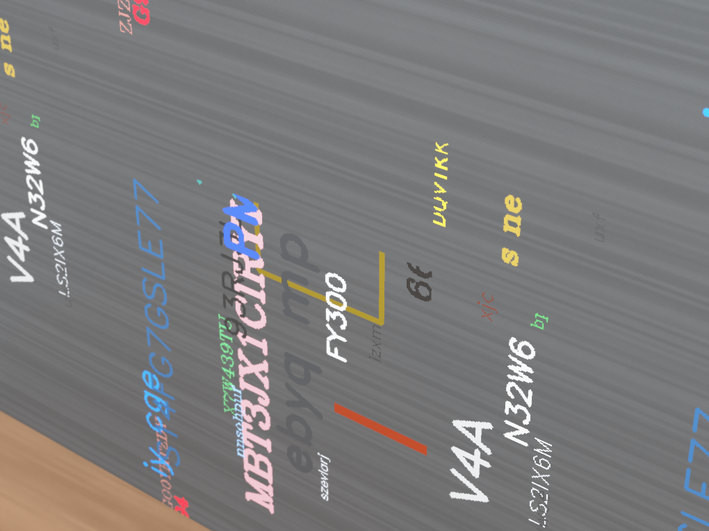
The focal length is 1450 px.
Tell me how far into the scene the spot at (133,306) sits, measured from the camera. I'd estimate 37.4 cm.
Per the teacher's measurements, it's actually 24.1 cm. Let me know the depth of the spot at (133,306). No need to estimate: it's 24.1 cm.
